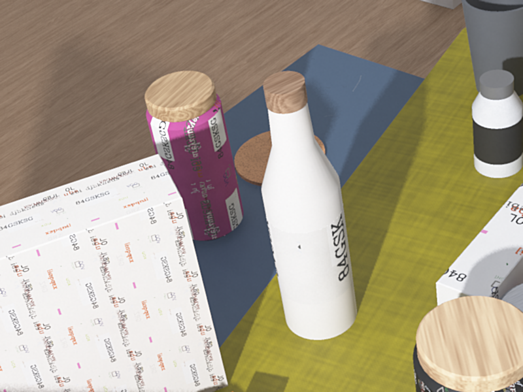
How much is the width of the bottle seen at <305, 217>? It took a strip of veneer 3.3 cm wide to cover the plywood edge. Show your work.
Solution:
Distance ≈ 85.4 cm
Edges: (265, 211), (341, 198)
Apparent size = √((341 − 265)² + (211 − 198)²) = 77 px
Focal length ≈ 1130 px
Real size = distance × apparent size / focal length = 85.4 × 77 / 1130 = 5.8 cm
